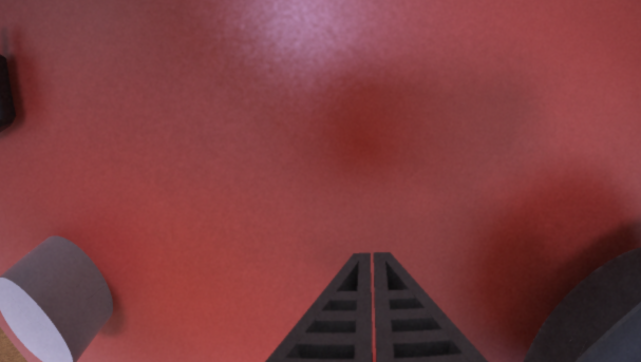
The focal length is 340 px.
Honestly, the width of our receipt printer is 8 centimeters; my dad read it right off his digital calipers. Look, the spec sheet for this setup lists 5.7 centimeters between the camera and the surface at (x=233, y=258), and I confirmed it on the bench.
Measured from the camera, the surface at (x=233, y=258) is 5.7 centimeters away.
